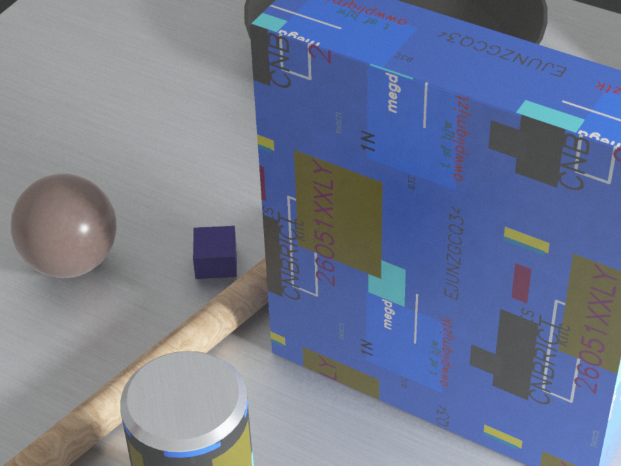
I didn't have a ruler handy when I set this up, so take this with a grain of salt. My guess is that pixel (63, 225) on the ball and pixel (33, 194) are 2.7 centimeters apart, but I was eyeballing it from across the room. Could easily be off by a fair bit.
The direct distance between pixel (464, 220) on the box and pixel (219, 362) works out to 14.9 centimeters.
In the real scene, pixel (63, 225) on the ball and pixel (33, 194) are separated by 3.2 centimeters, point to point.
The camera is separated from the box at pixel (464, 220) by 70.9 centimeters.
